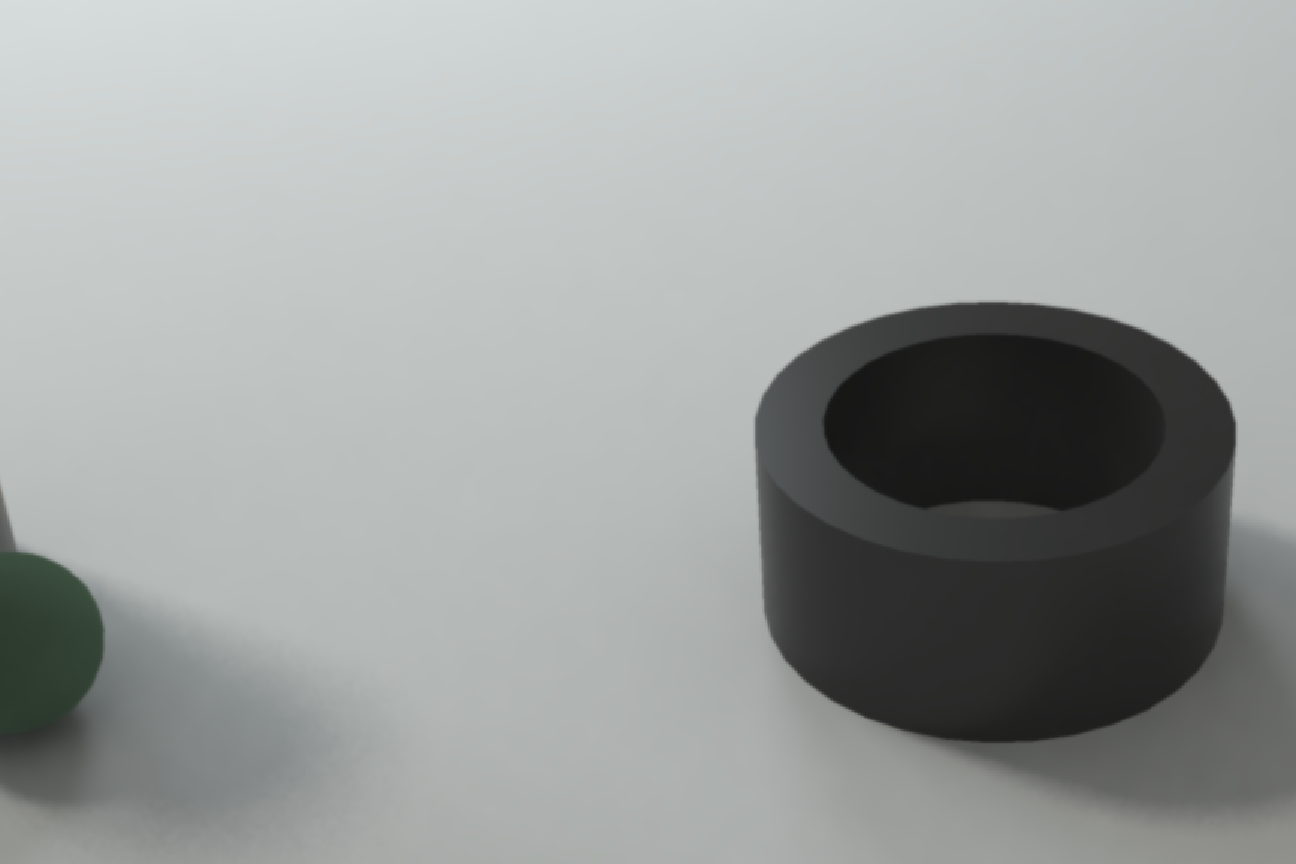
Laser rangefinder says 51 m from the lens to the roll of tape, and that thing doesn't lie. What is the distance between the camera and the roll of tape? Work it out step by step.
51 m can't be right, so I'll go by the picture.
Actual span ≈ 10.2 cm
Edge pixels: (760, 522), (1229, 522)
Span in the image = 1229 - 760 = 469 px
Focal length ≈ 2320 px
Depth = focal length · actual span / span in the image = 2320 · 10.2 / 469 = 50.5 cm
